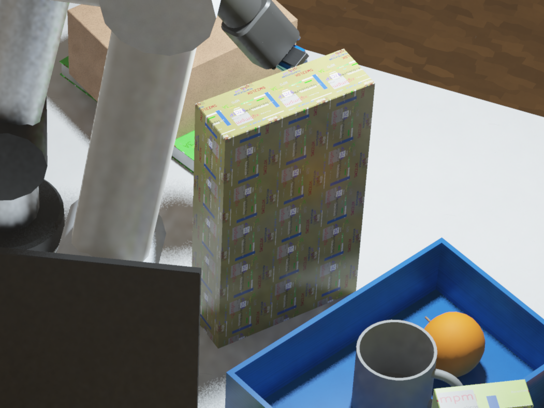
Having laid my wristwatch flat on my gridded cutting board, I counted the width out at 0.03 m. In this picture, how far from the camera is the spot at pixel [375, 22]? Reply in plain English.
3.92 m from the camera.
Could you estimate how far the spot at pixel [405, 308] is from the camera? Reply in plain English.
Looks like 2.6 m.
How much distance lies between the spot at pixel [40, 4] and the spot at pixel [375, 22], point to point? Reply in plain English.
They're about 1.58 m apart.
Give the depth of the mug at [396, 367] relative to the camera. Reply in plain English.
2.52 m, roughly.
